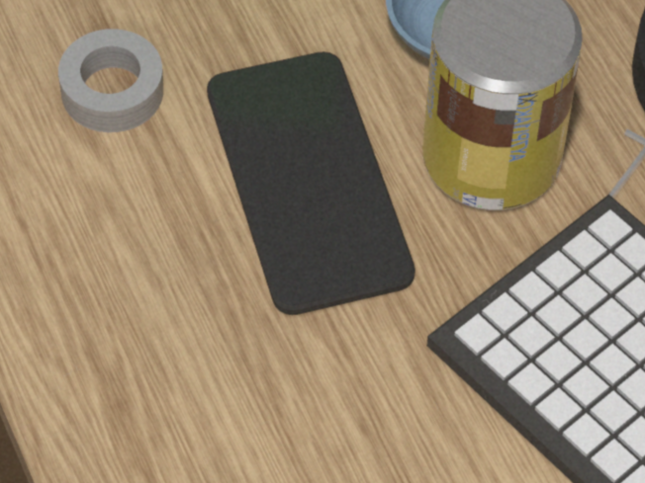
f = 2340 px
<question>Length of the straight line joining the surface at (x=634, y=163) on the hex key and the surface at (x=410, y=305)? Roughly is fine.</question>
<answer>roughly 15 cm</answer>
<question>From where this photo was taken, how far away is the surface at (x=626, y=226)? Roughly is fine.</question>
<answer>roughly 120 cm</answer>
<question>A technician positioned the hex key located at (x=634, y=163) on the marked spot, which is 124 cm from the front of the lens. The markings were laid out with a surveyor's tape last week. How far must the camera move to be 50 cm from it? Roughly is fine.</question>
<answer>74 cm</answer>
